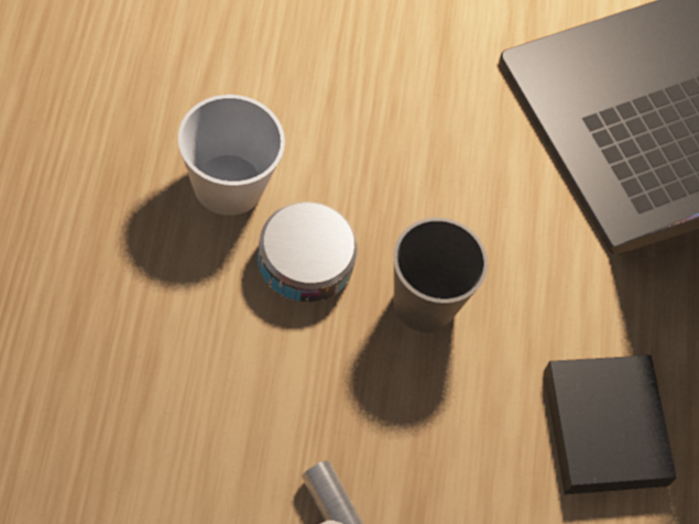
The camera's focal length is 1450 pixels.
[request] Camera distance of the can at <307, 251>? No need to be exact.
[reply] 125 cm
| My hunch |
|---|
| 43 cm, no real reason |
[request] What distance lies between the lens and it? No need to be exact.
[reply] 125 cm
